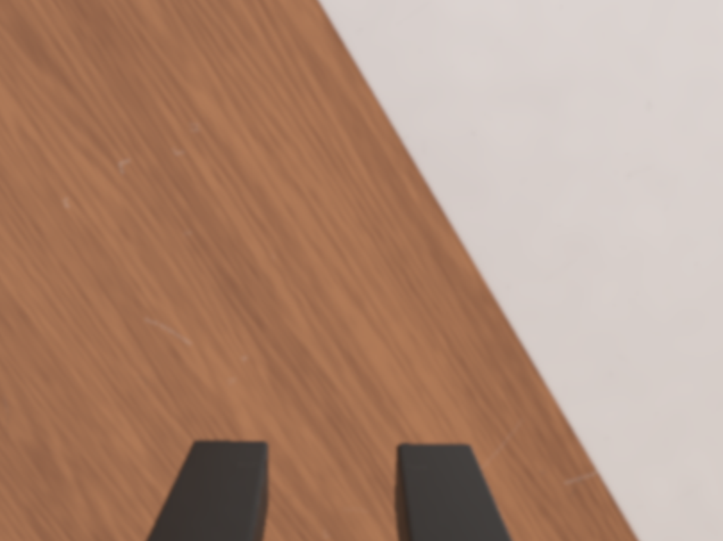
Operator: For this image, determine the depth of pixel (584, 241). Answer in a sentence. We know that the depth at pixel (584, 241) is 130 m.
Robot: About 128.2 centimeters, going by the photo. Is 130 m a typo?
